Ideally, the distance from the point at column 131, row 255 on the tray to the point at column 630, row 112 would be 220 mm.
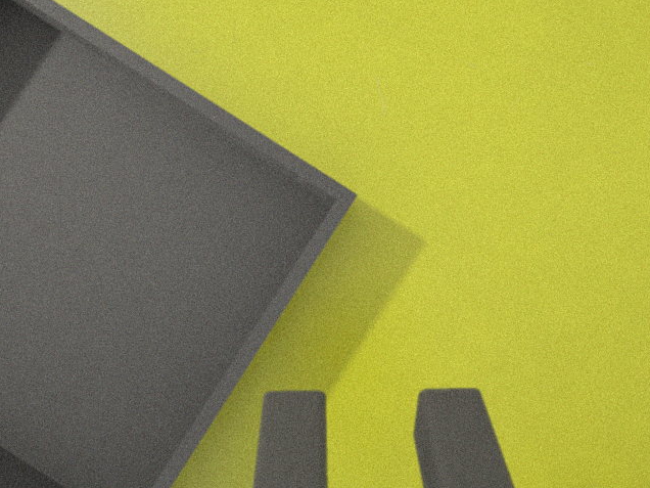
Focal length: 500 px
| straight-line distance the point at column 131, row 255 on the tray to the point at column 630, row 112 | 199 mm. |
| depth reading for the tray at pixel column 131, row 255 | 186 mm. |
